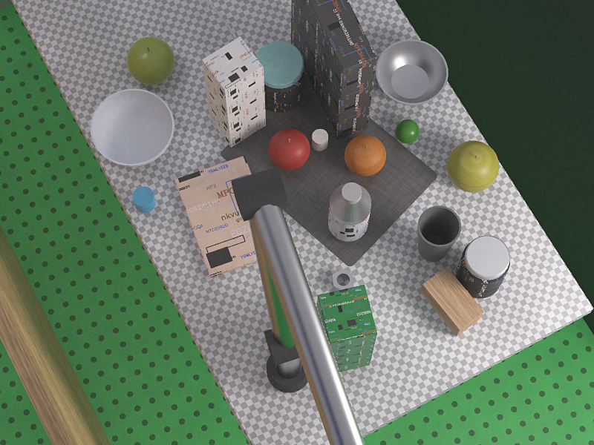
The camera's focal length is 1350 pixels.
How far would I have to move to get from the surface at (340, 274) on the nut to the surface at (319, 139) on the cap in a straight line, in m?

Close to 0.22 metres.

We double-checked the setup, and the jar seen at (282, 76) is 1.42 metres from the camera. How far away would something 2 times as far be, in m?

That comes to 2.84 metres.

